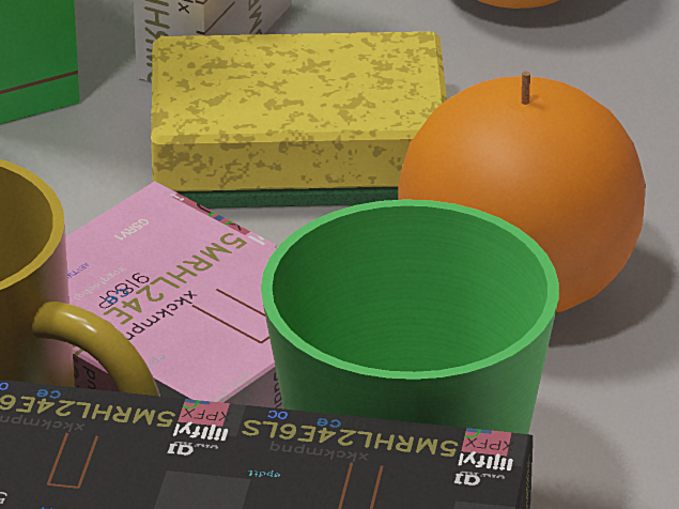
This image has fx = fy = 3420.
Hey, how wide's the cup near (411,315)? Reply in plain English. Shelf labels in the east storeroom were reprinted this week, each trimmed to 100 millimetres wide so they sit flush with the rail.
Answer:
In reality, the cup near (411,315) is 77 millimetres wide.
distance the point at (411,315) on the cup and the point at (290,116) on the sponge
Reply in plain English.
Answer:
The distance from the point at (411,315) on the cup to the point at (290,116) on the sponge is 139 millimetres.
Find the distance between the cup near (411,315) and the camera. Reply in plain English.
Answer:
The camera sees the cup near (411,315) at a depth of 954 millimetres.
